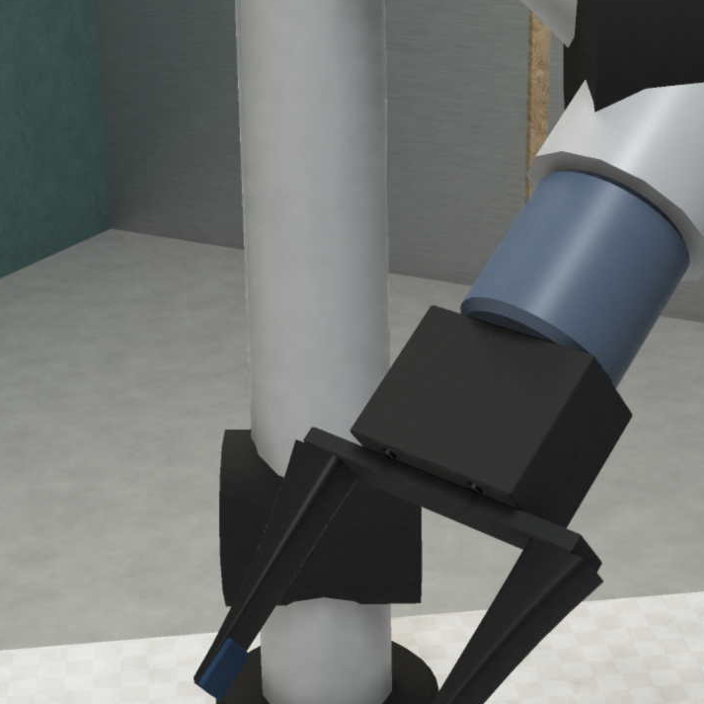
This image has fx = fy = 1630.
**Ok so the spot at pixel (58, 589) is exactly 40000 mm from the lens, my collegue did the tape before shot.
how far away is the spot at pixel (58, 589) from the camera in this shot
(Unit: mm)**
About 2287 mm, going by the photo. Is 40000 mm a typo?

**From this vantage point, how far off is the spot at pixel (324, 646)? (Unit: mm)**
790 mm

